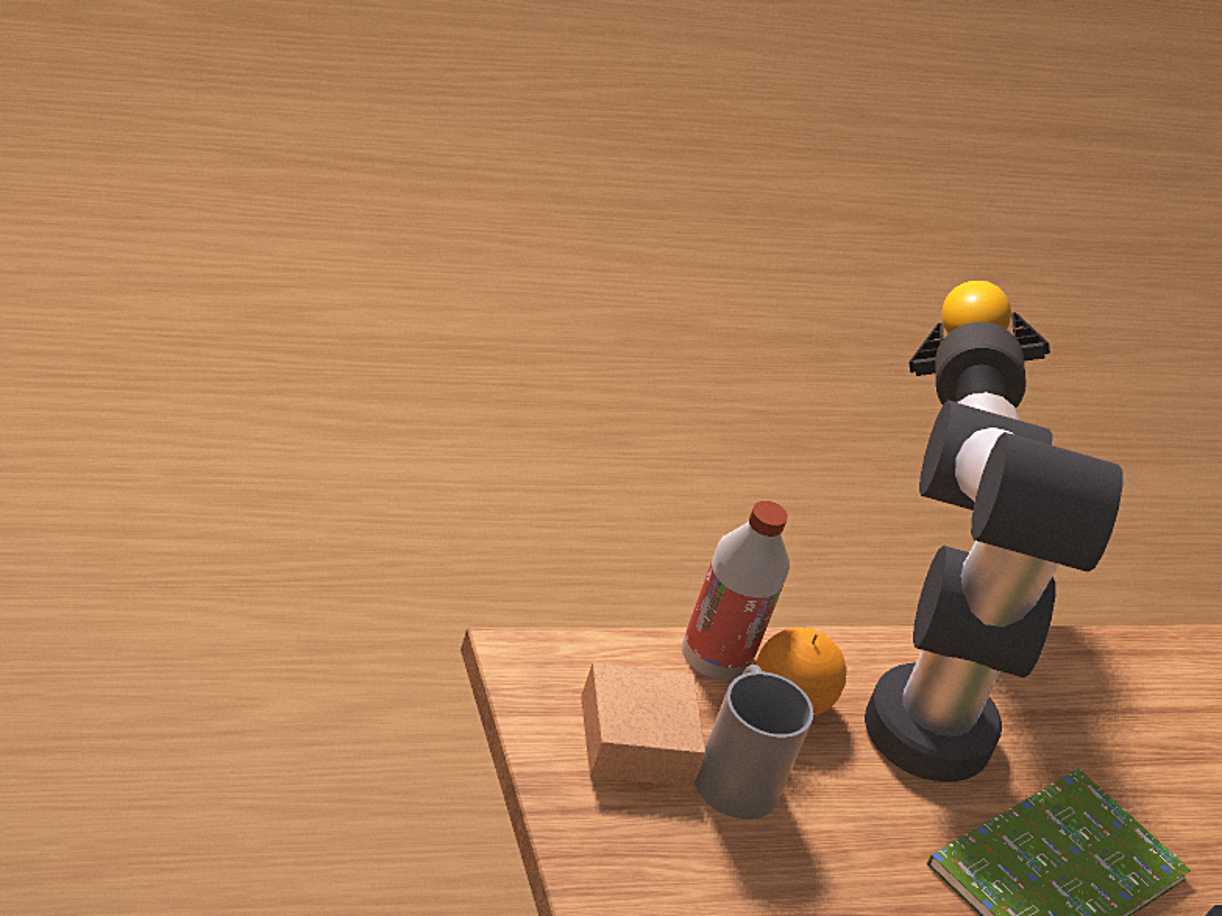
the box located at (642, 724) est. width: 0.1 m
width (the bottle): 0.06 m
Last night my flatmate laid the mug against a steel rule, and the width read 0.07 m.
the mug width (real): 0.07 m
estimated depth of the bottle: 2.44 m
